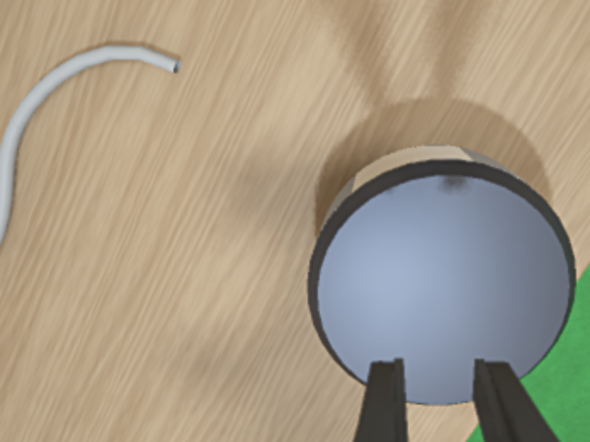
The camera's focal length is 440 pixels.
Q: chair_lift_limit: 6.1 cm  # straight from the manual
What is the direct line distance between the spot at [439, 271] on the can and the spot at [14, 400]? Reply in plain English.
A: That's roughly 18.7 cm.
